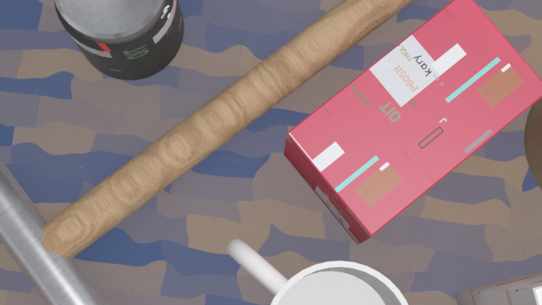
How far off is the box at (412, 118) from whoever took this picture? Looks like 55.8 cm.
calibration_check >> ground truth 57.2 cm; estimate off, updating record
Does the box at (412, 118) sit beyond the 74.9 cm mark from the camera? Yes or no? no
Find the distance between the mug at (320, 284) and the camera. It's 63.8 cm away.
